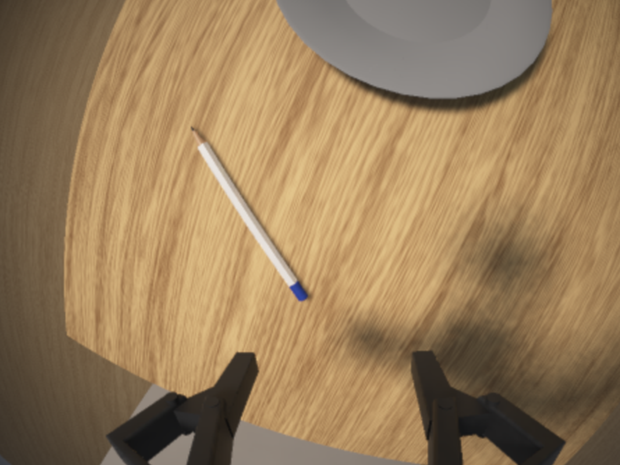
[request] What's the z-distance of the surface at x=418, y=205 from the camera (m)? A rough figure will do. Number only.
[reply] 0.2
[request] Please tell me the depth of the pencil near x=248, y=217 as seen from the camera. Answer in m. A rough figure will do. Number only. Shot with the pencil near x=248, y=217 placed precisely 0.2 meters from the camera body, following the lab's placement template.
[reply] 0.2
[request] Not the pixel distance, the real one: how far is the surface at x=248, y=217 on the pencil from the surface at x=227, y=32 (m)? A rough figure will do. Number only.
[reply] 0.12
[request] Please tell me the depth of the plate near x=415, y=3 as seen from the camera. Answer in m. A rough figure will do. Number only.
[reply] 0.16
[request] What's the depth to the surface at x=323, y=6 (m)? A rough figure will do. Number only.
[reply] 0.16
